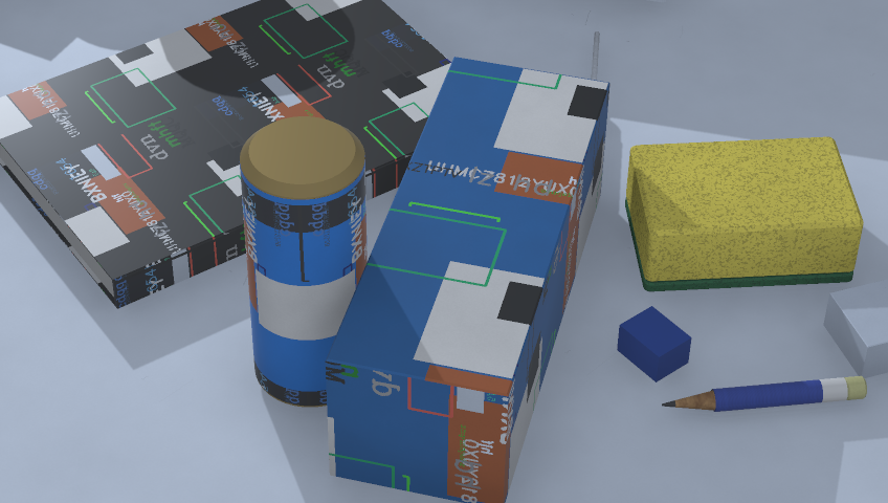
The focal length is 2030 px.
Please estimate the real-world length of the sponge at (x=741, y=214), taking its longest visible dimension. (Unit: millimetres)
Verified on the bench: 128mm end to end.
128

